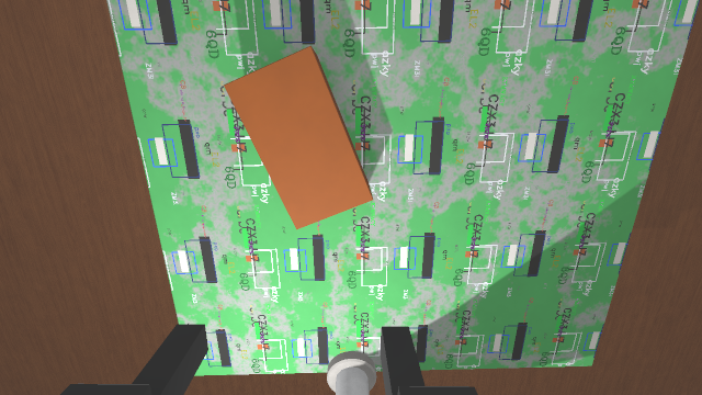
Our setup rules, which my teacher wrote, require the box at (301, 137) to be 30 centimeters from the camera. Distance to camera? Roughly 35.9 centimeters.
